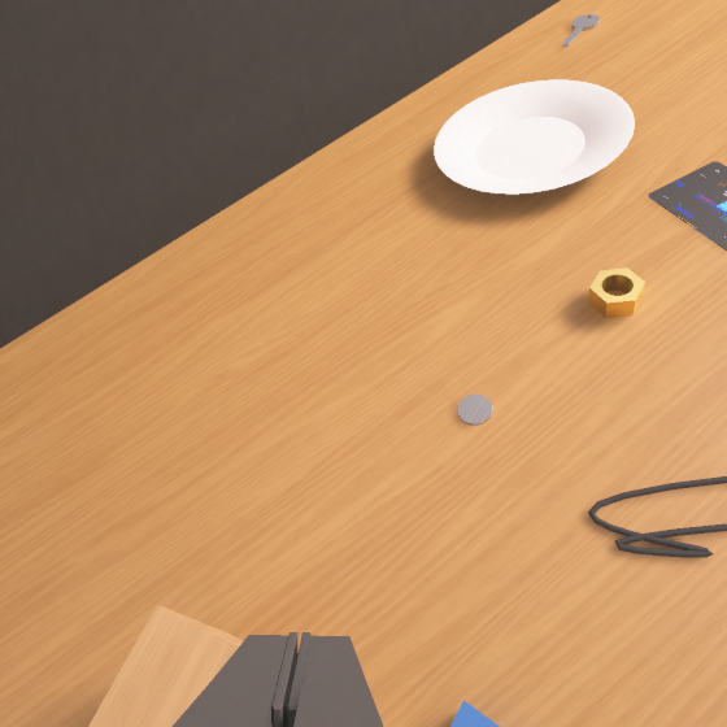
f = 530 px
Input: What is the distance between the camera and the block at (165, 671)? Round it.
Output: about 0.2 meters
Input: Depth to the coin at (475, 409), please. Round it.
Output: about 0.3 meters
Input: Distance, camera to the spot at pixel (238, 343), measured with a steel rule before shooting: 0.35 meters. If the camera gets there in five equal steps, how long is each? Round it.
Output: 0.07 meters
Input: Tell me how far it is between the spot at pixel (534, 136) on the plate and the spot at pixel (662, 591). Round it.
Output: about 0.31 meters
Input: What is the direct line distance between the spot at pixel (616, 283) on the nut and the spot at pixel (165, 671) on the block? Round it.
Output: about 0.28 meters
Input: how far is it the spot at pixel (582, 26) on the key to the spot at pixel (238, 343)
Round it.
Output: about 0.41 meters
